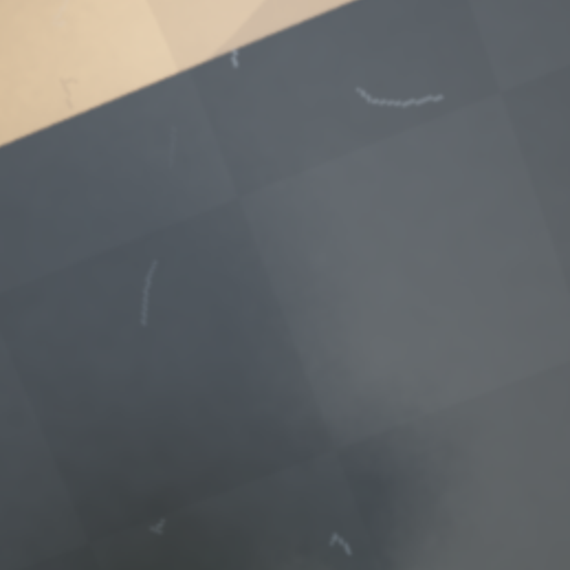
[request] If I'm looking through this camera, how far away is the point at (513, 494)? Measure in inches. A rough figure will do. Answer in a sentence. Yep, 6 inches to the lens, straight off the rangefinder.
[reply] Measured from the camera, the point at (513, 494) is 6 inches away.
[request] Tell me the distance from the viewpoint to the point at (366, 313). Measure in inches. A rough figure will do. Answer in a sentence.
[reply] Along the camera's viewing axis, the point at (366, 313) is 6 inches out.
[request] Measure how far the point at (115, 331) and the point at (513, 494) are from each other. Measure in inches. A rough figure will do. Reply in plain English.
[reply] Straight-line distance, the point at (115, 331) to the point at (513, 494): 3 inches.
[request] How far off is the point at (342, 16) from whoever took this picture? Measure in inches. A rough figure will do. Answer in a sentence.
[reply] The depth of the point at (342, 16) is 6 inches.
